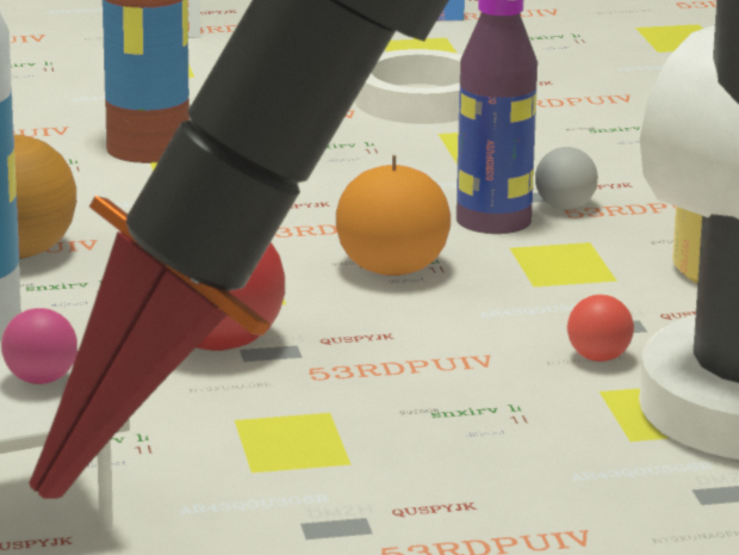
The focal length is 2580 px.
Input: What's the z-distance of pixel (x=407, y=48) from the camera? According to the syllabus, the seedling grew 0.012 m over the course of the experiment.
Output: 2.1 m
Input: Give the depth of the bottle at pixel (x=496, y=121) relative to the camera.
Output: 1.7 m
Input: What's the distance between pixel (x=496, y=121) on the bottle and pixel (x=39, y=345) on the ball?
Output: 0.5 m
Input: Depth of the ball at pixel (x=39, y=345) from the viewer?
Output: 1.3 m
